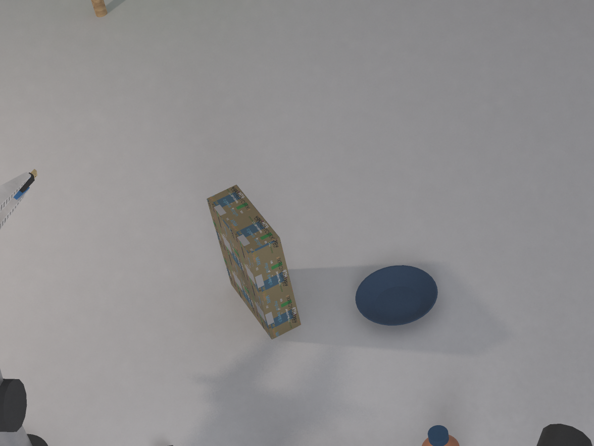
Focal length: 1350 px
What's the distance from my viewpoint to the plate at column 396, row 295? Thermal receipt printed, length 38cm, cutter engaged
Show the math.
True size ~ 14.2 cm
Endpoints: (355, 295), (437, 295)
Apparent size = 437 - 355 = 82 px
Distance from the camera = focal length * true size / apparent size = 1350 * 14.2 / 82 = 233.8 cm
